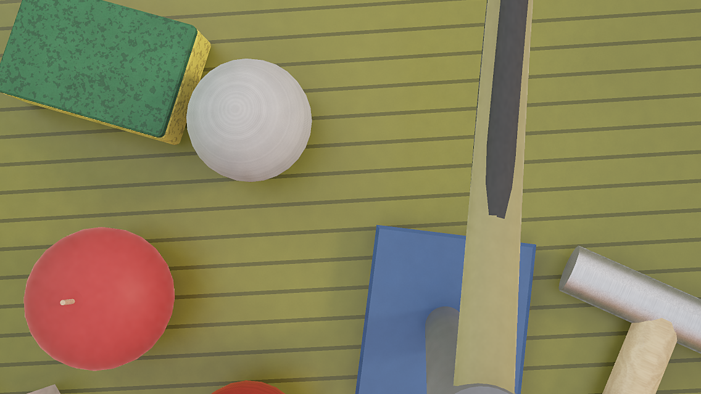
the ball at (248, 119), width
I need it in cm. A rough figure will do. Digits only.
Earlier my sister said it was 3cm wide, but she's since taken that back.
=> 6
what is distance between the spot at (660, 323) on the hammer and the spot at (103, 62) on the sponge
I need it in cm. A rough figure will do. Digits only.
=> 33
